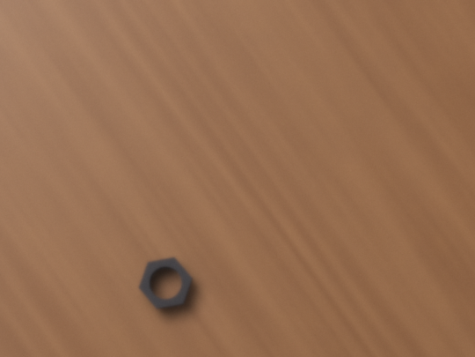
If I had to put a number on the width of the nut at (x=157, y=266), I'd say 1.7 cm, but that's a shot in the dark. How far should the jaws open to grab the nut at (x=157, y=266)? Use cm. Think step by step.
Depth ≈ 51.0 cm
Endpoints: (147, 262), (183, 303)
Span in the image = √((183 - 147)² + (303 - 262)²) = 55 px
Focal length ≈ 1890 px
Physical span = depth × span in the image / focal length = 51.0 × 55 / 1890 = 1.5 cm
